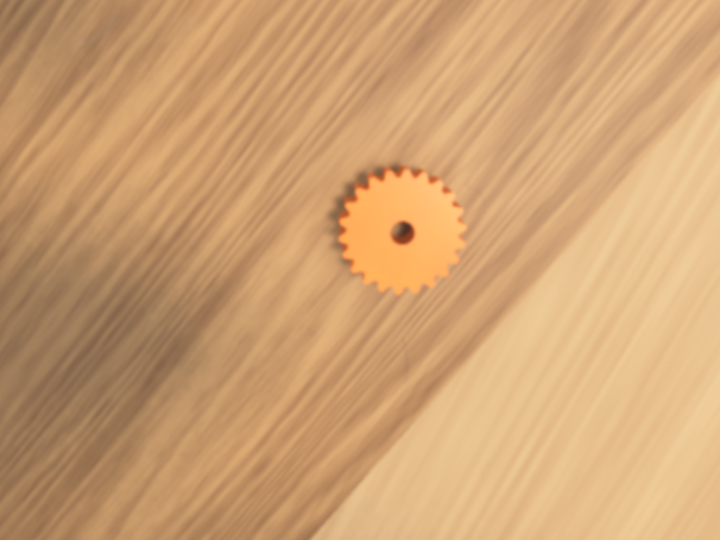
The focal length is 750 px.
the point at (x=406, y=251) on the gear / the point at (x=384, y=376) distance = 1.8 inches
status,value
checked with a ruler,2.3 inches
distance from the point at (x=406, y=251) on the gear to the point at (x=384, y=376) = 2.3 inches
